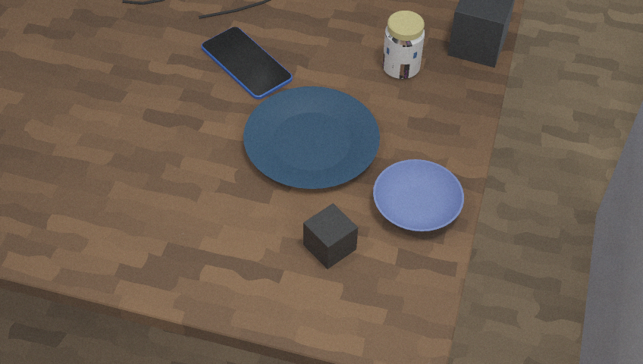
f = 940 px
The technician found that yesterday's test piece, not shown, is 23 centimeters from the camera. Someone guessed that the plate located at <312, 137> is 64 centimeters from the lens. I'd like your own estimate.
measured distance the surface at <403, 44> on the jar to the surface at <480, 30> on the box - 13 centimeters
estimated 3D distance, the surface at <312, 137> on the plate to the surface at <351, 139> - 6 centimeters
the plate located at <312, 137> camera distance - 139 centimeters
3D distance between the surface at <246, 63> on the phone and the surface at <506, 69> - 41 centimeters
